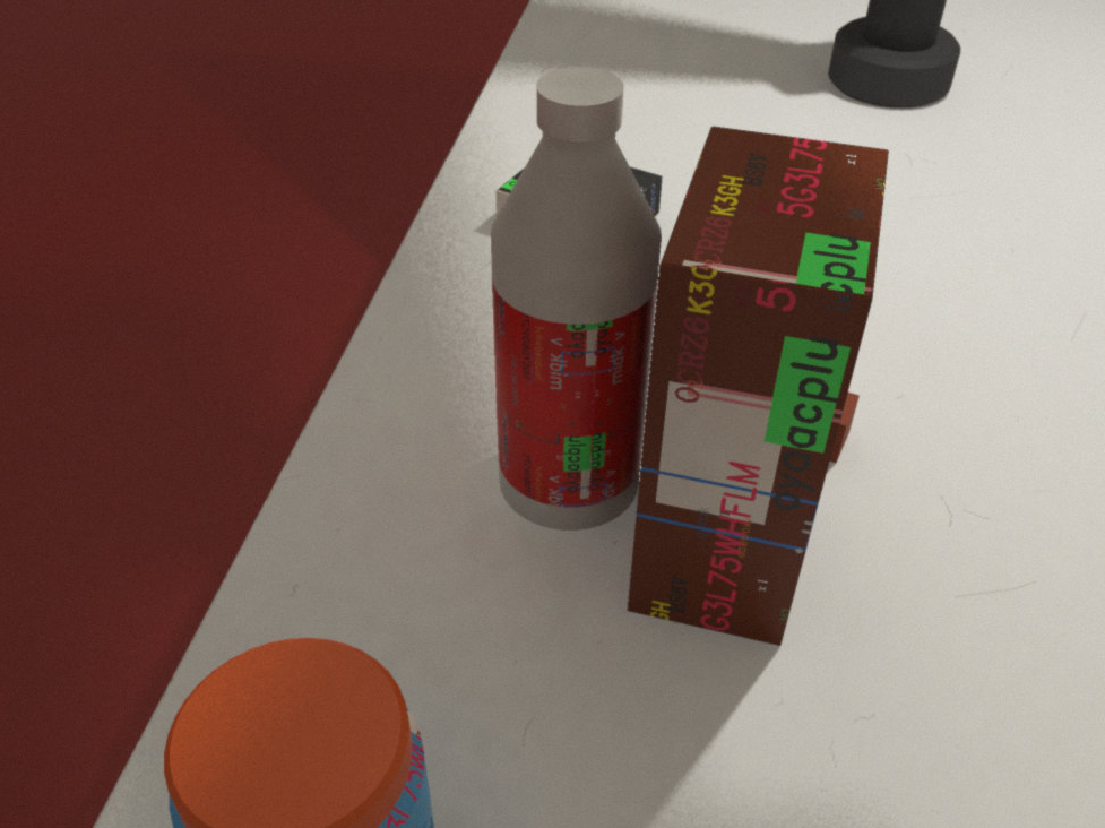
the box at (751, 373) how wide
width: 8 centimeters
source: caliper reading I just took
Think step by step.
True size = 8.0 cm (given)
Answer: 8.0 cm
